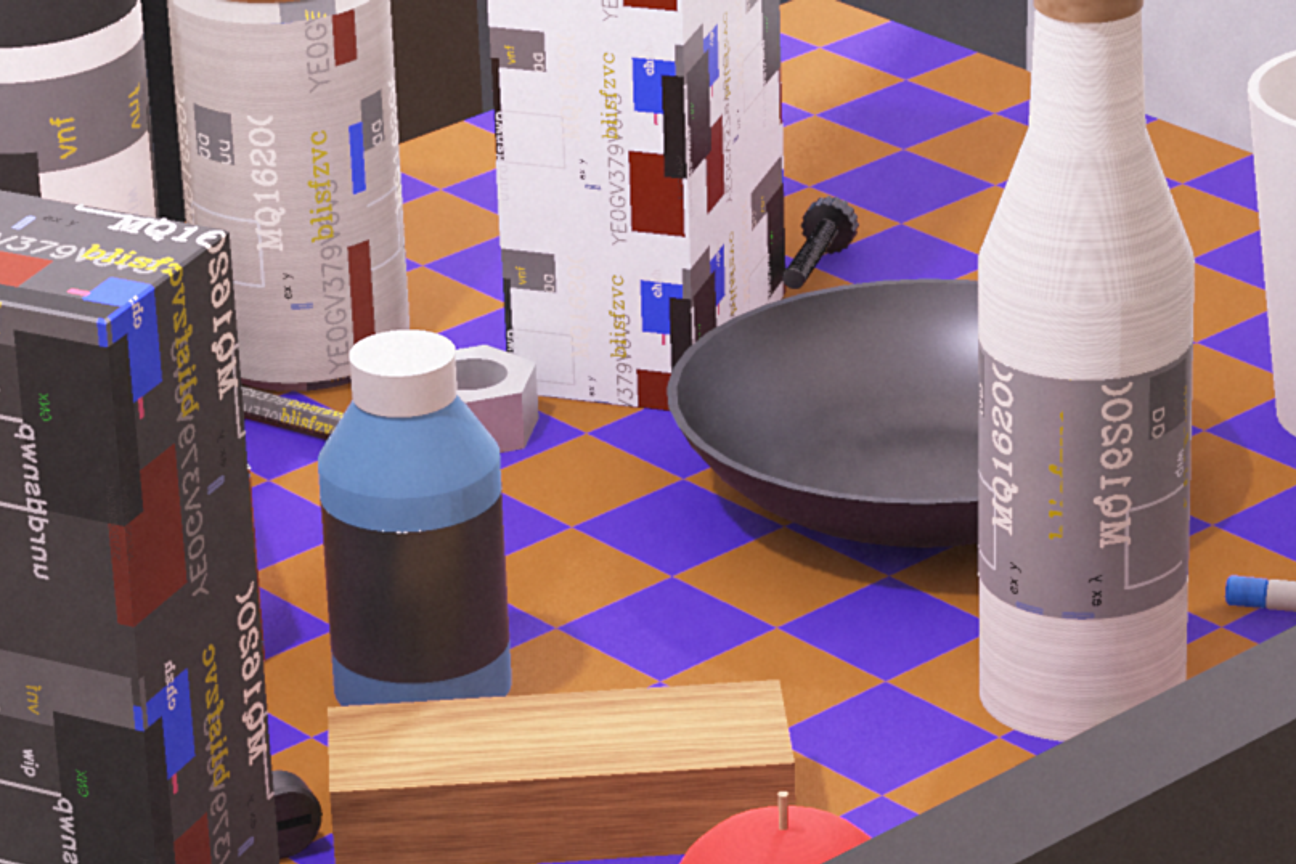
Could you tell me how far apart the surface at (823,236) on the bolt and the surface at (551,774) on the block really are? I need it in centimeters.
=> about 40 cm
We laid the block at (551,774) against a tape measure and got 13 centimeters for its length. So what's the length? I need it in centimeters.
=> 13 cm
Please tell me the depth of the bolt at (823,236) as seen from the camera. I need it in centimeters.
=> about 176 cm
